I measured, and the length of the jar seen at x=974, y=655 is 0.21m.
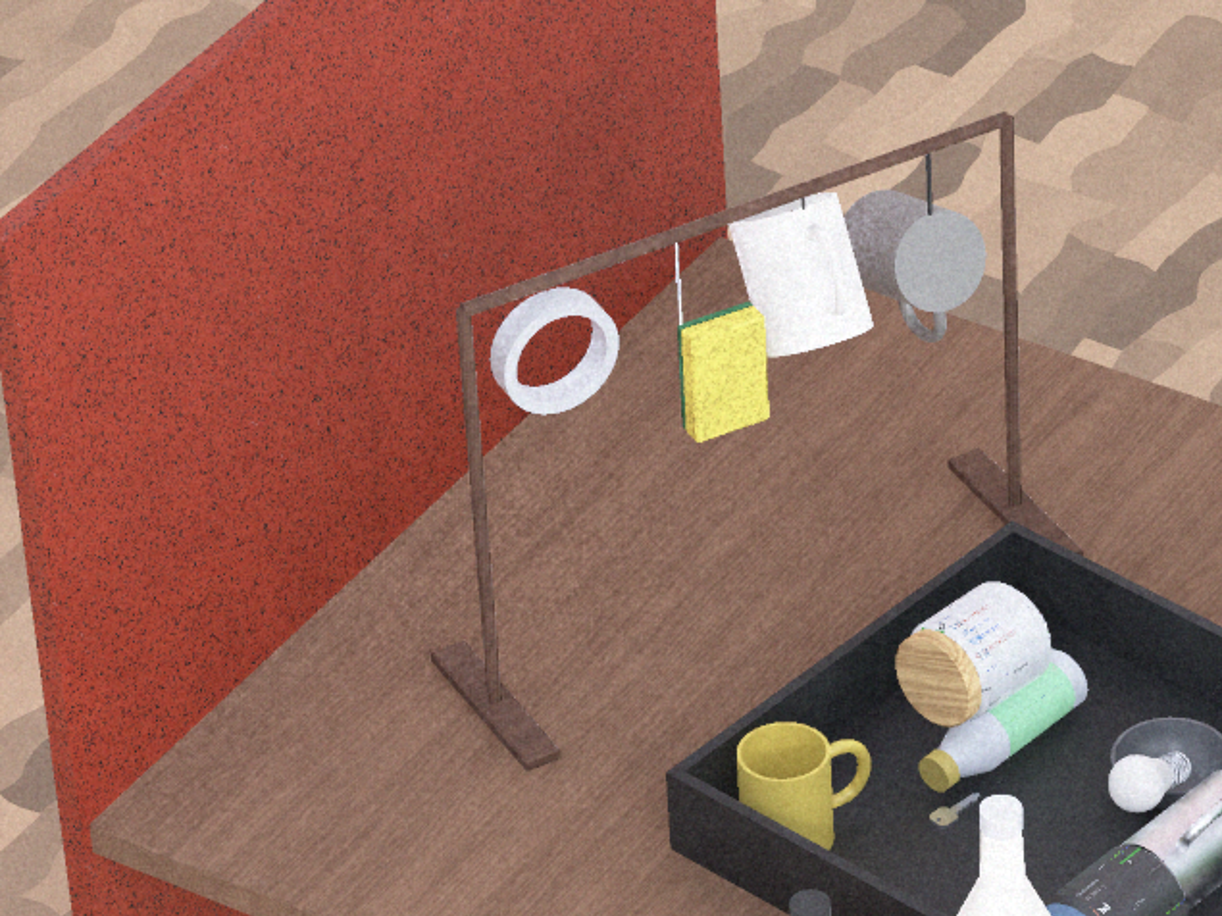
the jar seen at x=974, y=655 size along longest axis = 0.21m
